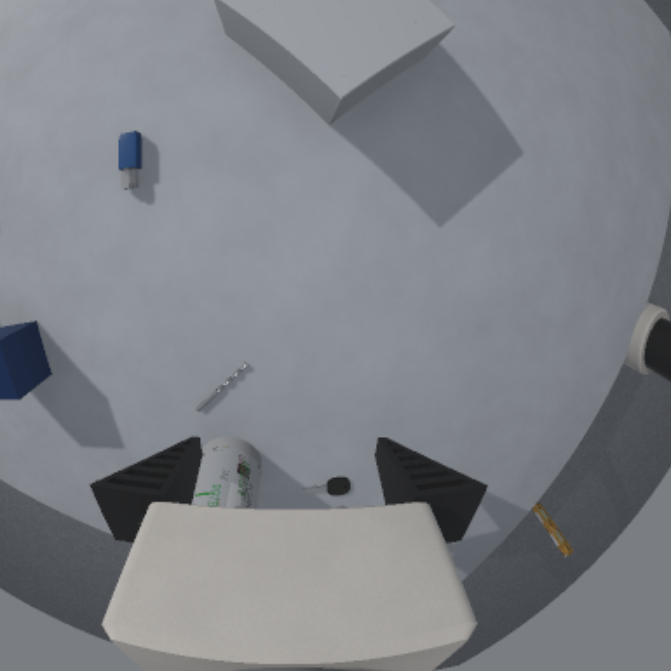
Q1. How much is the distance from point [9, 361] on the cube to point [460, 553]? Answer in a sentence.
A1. As the crow flies, point [9, 361] on the cube to point [460, 553] is 575mm.

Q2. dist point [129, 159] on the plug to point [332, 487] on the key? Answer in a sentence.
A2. In the real scene, point [129, 159] on the plug and point [332, 487] on the key are separated by 332mm, point to point.

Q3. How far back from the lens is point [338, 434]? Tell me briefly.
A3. Point [338, 434] sits 291mm from the camera.

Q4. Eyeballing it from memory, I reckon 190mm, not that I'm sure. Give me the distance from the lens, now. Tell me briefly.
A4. Point [338, 434] sits 291mm from the camera.

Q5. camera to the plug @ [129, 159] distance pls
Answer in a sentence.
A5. Relative to the camera, the plug @ [129, 159] sits at a depth of 183mm.

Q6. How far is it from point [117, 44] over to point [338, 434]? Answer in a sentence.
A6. A straight line from point [117, 44] to point [338, 434] would be 388mm long.

